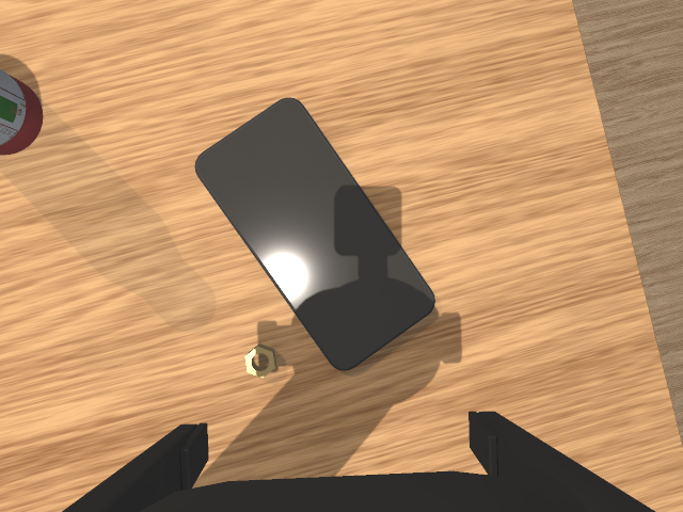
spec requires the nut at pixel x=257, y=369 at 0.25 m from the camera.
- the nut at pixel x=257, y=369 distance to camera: 0.253 m
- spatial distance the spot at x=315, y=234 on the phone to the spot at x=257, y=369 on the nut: 0.085 m
